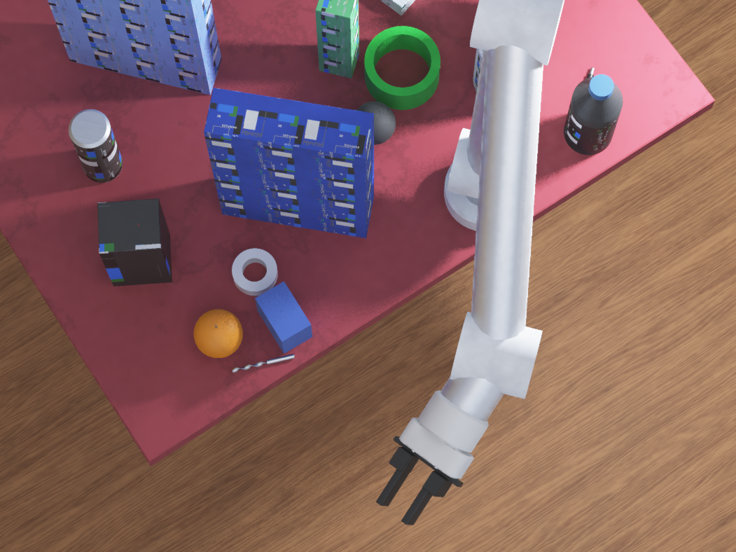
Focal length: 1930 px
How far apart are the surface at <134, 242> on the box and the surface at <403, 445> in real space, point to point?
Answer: 0.42 metres
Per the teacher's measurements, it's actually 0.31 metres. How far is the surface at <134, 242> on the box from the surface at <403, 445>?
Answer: 0.31 metres
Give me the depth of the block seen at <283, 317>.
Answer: 1.77 metres
